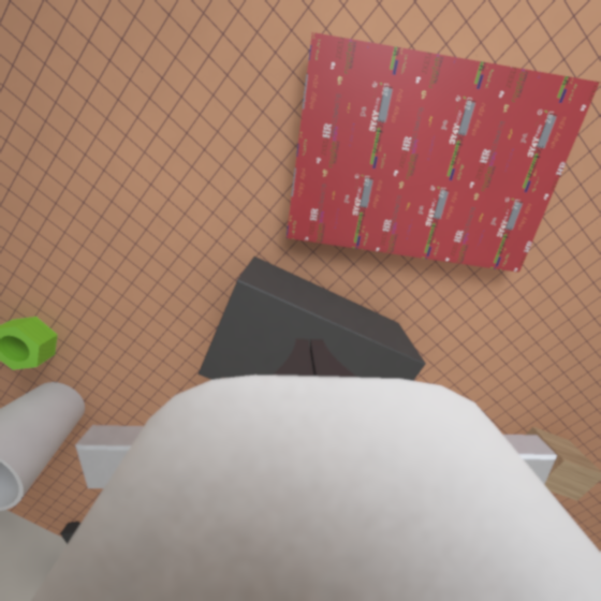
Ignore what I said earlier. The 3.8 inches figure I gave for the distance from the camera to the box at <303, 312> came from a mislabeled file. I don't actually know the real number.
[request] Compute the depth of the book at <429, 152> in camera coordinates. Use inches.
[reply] 7.8
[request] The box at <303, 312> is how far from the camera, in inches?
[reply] 7.3
